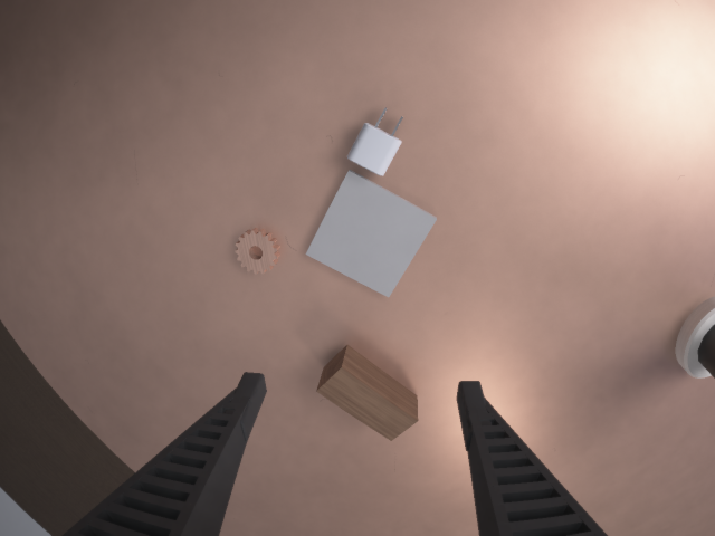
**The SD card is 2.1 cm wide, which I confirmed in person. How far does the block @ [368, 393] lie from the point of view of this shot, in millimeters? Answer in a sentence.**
The depth is 321 mm.

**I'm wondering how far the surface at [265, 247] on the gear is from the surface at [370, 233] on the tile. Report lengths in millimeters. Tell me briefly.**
About 83 mm, straight-line.

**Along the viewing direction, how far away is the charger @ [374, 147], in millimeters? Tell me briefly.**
About 267 mm.

